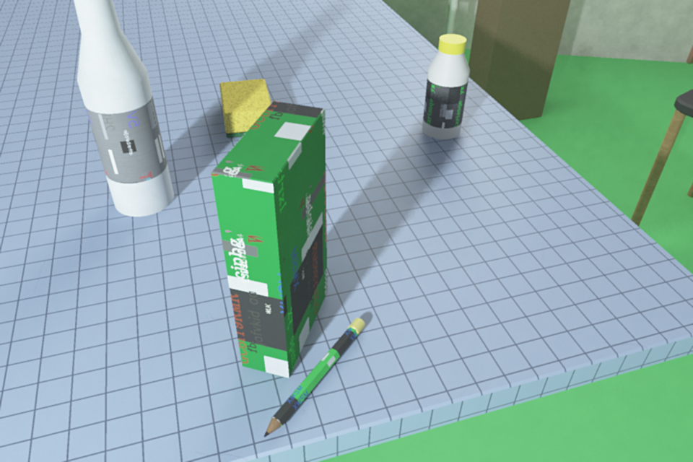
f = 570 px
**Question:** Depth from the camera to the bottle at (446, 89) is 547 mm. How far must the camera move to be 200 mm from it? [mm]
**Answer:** 347 mm

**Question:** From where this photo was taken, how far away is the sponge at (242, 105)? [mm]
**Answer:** approx. 575 mm

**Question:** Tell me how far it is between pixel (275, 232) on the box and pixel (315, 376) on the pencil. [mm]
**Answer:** approx. 109 mm

